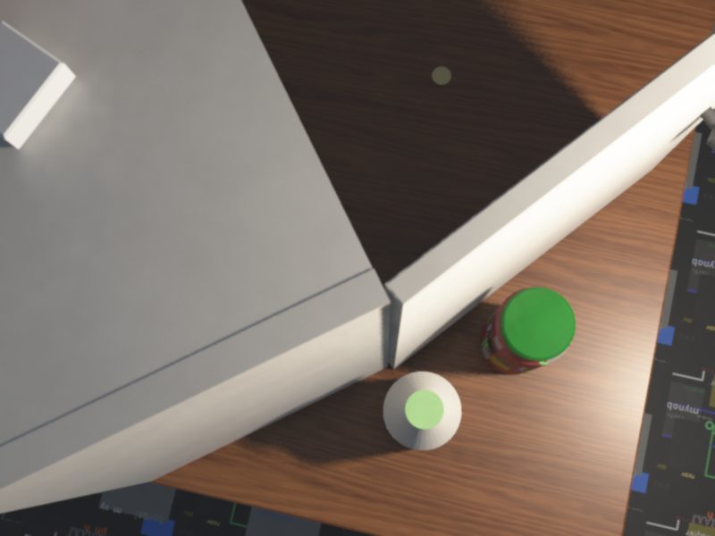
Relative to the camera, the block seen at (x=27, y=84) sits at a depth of 46 centimeters.
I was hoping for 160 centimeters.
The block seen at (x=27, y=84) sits 46 centimeters from the camera.
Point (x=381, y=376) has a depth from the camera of 91.6 centimeters.
